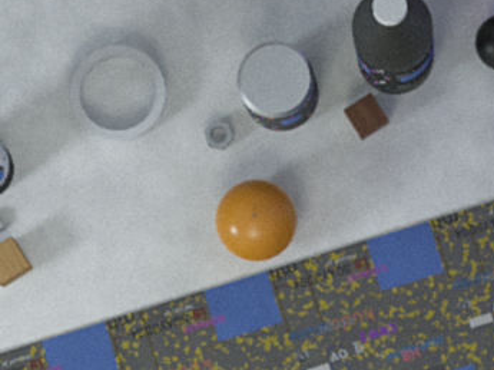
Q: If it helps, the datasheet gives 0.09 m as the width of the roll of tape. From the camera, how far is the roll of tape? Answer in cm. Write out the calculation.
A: True span = 9.0 cm (your figure)
Edge pixels: (84, 59), (153, 128)
Span in pixels = √((153 - 84)² + (128 - 59)²) = 98 px
Focal length ≈ 3190 px
Distance = focal length × true span / span in pixels = 3190 × 9.0 / 98 = 293.0 cm
